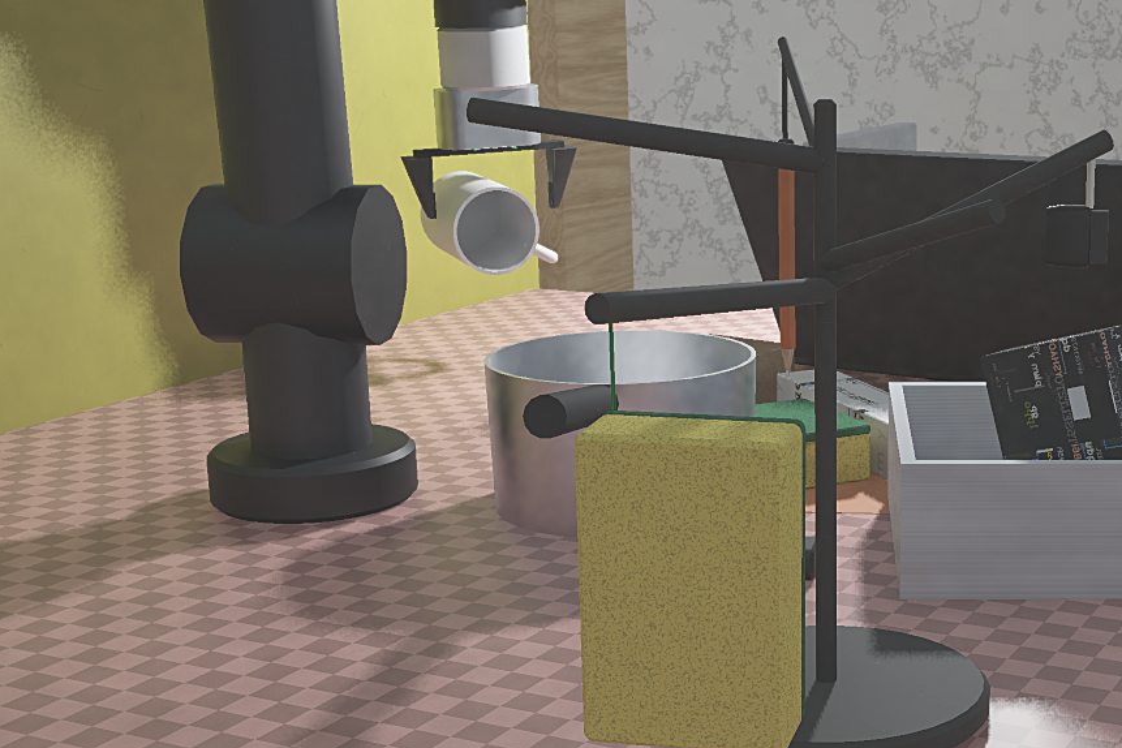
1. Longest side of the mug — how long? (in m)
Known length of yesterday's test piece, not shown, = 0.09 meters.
Probably 0.11 meters.
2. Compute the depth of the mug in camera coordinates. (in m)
That's 1.603 meters.
